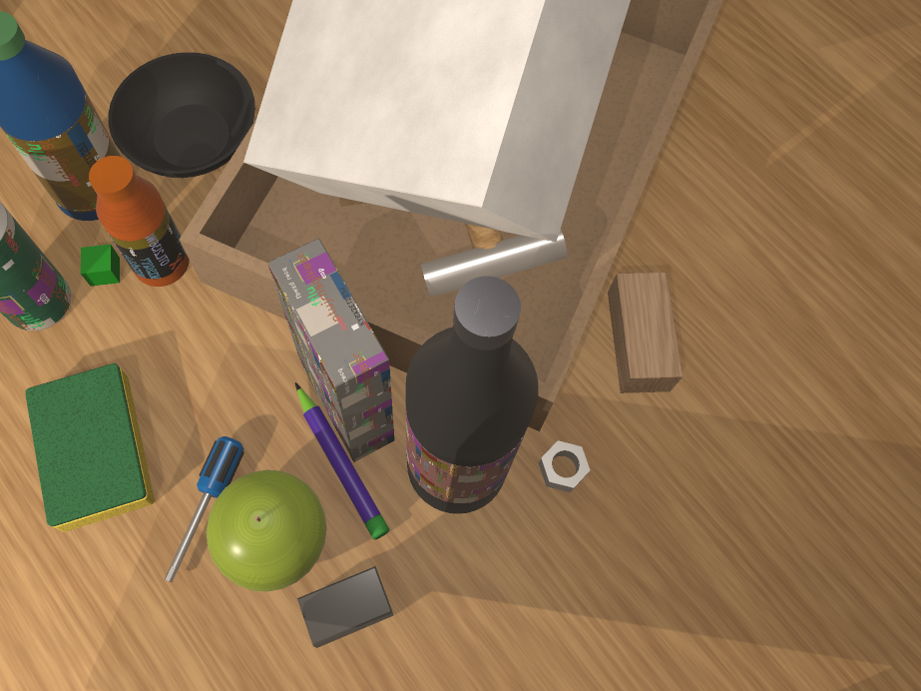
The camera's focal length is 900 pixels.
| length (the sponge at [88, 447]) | 11 cm |
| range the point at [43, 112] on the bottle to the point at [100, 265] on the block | 13.5 cm |
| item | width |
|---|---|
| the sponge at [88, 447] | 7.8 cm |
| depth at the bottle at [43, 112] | 66.5 cm |
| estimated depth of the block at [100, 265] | 75.7 cm |
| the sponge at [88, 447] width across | 7.8 cm |
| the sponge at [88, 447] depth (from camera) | 69 cm |
